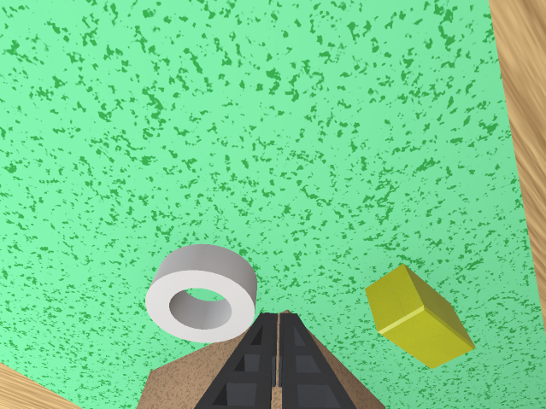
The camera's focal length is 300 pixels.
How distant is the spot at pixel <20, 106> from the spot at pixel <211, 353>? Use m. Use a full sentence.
The direct distance between the spot at pixel <211, 353> and the spot at pixel <20, 106> works out to 0.165 metres.
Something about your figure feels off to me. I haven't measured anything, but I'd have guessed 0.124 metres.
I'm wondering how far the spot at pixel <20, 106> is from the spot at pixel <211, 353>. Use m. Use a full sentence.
The distance from the spot at pixel <211, 353> to the spot at pixel <20, 106> is 0.165 metres.
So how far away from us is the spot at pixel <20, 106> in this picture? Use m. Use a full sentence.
In camera coordinates, the spot at pixel <20, 106> has a depth of 0.125 metres.
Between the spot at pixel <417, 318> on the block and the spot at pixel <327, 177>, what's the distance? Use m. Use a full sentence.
A straight line from the spot at pixel <417, 318> on the block to the spot at pixel <327, 177> would be 0.079 metres long.
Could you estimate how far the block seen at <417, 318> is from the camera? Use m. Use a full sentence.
The depth of the block seen at <417, 318> is 0.142 metres.
